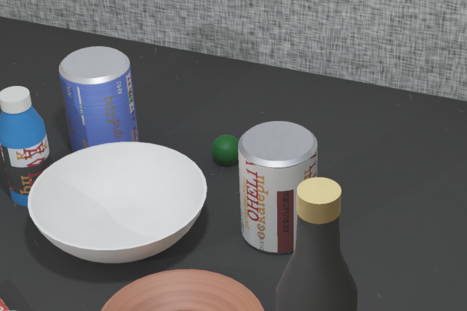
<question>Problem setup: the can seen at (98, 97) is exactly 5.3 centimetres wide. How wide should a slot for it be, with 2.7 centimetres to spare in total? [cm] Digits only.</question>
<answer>8</answer>
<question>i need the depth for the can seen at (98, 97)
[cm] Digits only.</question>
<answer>78.1</answer>
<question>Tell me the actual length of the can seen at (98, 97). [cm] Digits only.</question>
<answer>7.6</answer>
